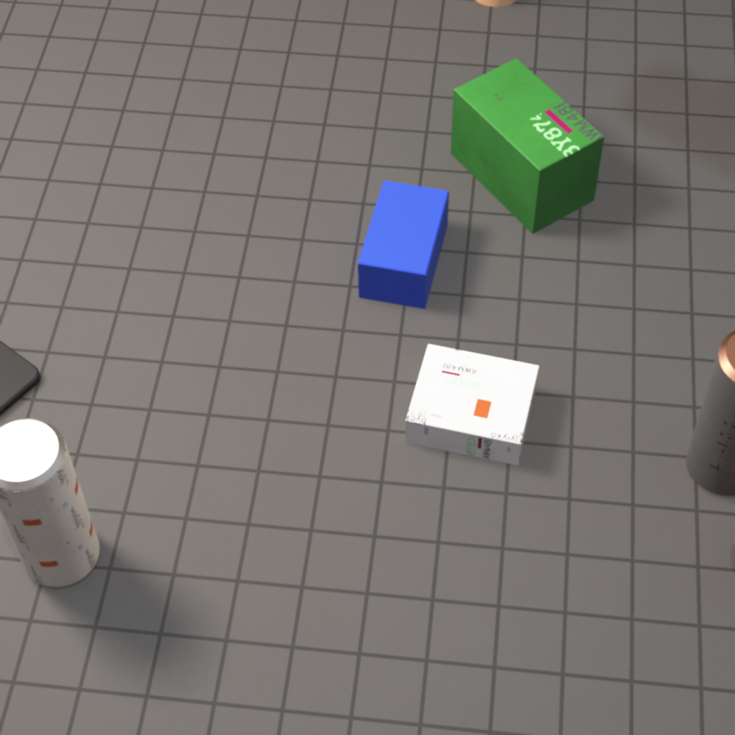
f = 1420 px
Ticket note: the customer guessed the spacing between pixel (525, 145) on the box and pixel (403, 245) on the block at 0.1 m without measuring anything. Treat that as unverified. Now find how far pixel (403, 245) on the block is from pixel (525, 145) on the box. roughly 0.126 m
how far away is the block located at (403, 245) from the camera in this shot roughly 1.094 m
